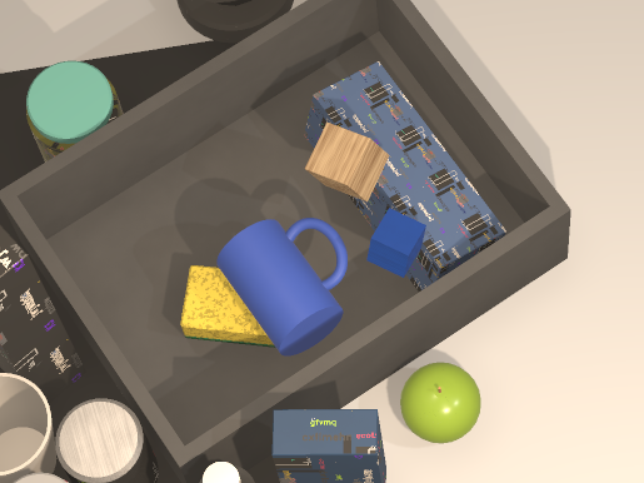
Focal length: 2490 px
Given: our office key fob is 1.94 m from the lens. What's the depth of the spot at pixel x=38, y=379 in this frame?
About 2.18 m.
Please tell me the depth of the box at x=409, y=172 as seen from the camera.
The camera is 2.21 m from the box at x=409, y=172.
